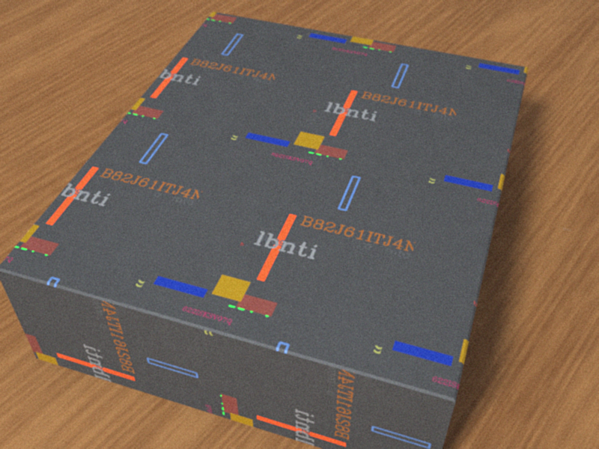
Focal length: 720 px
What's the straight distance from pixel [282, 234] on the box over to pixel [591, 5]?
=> Between pixel [282, 234] on the box and pixel [591, 5], the distance is 35.9 centimetres.
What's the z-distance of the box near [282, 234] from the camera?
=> The camera sees the box near [282, 234] at a depth of 27.8 centimetres.
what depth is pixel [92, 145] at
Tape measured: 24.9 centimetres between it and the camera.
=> Measured from the camera, pixel [92, 145] is 24.9 centimetres away.
